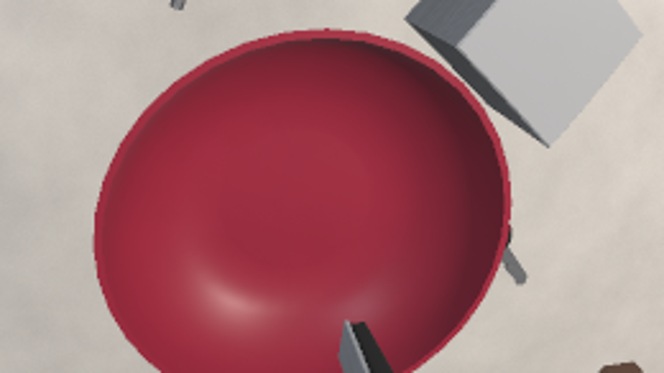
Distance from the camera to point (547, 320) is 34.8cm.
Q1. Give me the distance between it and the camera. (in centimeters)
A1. 34.8cm

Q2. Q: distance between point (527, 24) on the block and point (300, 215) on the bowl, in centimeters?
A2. 12cm

